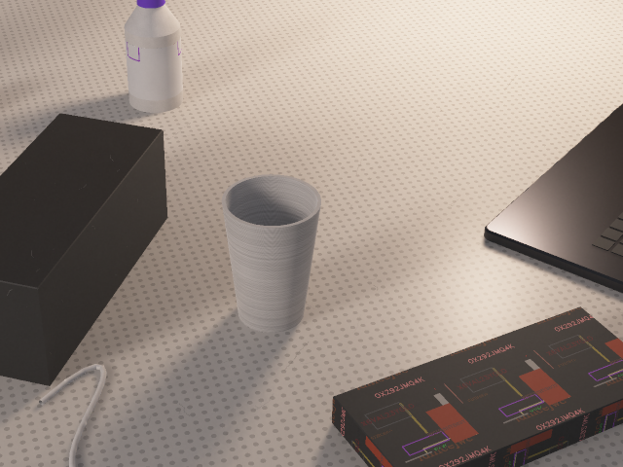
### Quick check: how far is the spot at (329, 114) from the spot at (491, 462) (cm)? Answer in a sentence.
Measured in 3D, the distance from the spot at (329, 114) to the spot at (491, 462) is 56.3 cm.

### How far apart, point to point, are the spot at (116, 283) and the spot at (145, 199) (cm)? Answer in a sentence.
The direct distance between the spot at (116, 283) and the spot at (145, 199) works out to 8.4 cm.

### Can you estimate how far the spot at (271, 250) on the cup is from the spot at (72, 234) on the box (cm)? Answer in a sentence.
Going straight from the spot at (72, 234) on the box to the spot at (271, 250) on the cup covers 15.8 cm.

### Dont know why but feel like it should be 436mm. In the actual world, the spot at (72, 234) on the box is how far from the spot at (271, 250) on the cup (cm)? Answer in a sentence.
The segment joining the spot at (72, 234) on the box and the spot at (271, 250) on the cup has a length of 15.8 cm.

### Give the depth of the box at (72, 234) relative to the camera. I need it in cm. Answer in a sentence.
The distance between the lens and the box at (72, 234) is 99 cm.

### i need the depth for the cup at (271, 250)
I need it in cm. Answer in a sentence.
The distance from the camera to the cup at (271, 250) is 98.9 cm.

